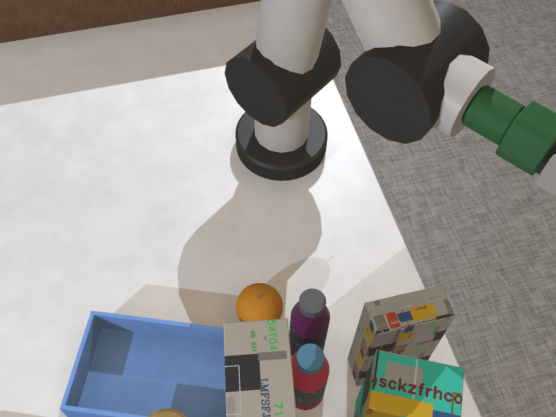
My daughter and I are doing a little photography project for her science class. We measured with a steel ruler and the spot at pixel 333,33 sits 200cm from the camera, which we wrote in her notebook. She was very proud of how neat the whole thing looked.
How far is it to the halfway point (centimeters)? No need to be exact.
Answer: 100cm
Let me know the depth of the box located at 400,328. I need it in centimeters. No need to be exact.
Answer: Roughly 64cm
